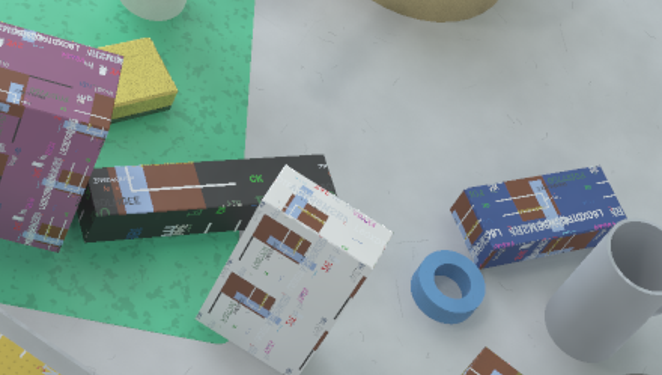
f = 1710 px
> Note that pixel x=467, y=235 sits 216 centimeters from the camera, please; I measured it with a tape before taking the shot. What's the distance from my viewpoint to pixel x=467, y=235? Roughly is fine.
216 centimeters, going by the figure you gave.
